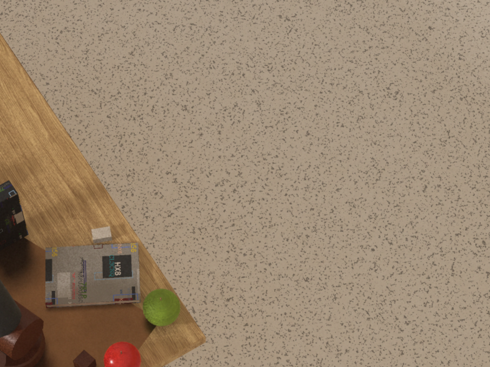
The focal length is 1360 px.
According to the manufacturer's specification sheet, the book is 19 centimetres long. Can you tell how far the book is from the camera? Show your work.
Actual span ≈ 19.0 cm (as stated)
Edges: (45, 277), (139, 272)
Apparent span = √((139 − 45)² + (277 − 272)²) = 94 px
Depth = focal length × actual span / apparent span = 1360 × 19.0 / 94 = 274.9 cm
